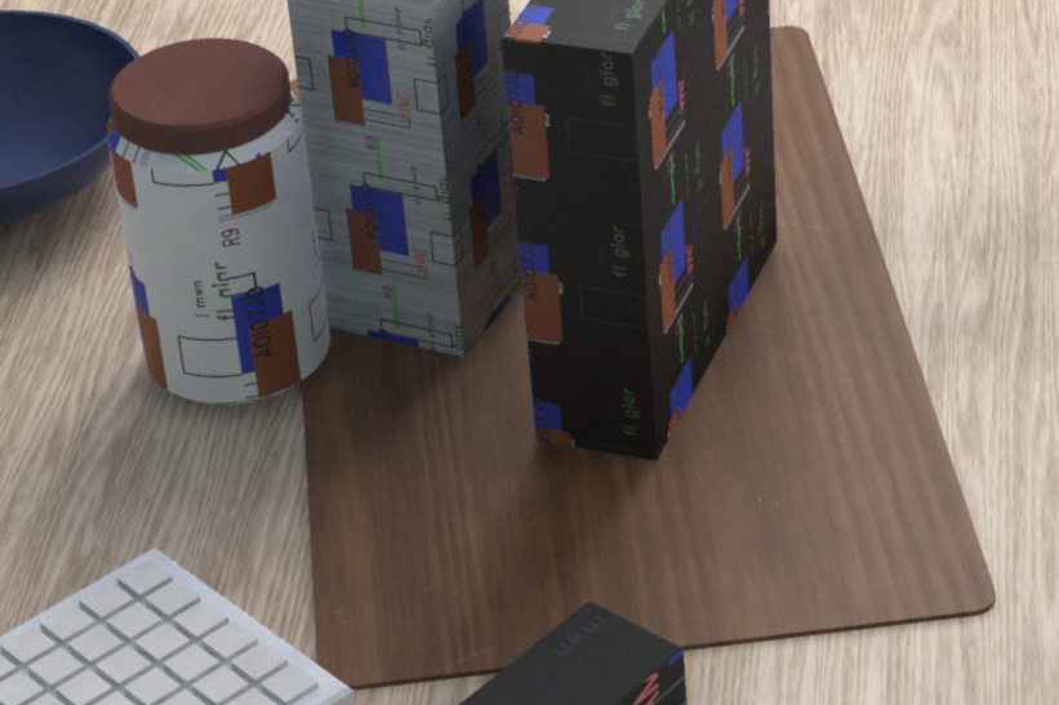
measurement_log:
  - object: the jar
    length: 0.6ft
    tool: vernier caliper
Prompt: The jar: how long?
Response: 0.6ft end to end.

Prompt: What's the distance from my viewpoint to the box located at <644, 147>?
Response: Depth: 4.8ft.

